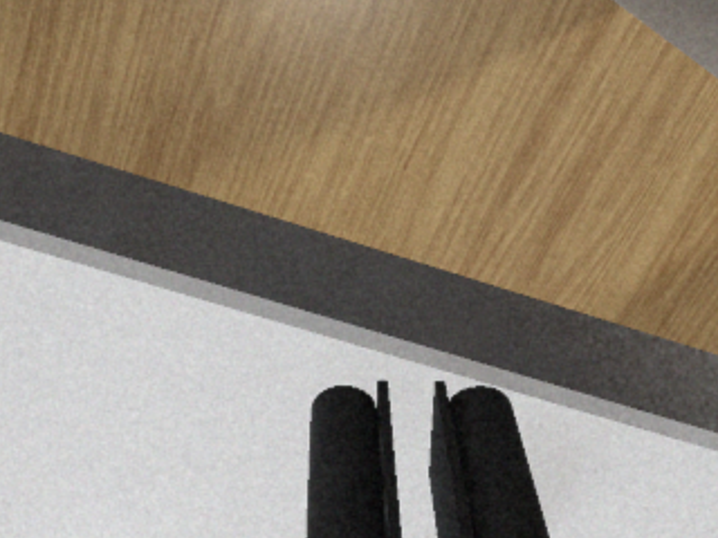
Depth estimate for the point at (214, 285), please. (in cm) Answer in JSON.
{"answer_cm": 11.9}

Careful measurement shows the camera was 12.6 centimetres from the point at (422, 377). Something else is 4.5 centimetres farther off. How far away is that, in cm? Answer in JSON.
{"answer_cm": 17.1}

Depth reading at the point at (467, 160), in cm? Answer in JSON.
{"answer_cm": 78.5}

